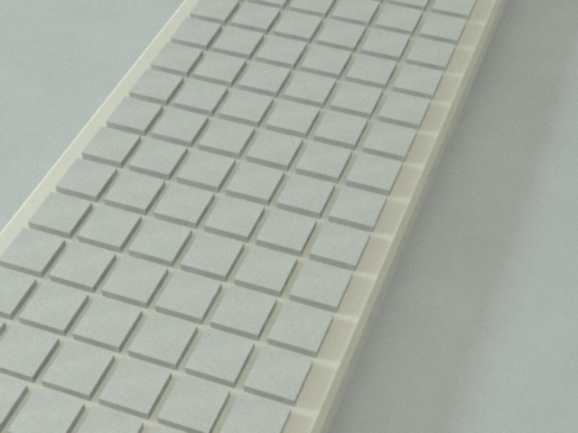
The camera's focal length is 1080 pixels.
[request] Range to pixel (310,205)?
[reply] about 14.6 inches
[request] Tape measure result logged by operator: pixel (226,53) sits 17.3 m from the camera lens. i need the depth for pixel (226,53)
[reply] About 17.3 inches, going by the photo. Is 17.3 m a typo?
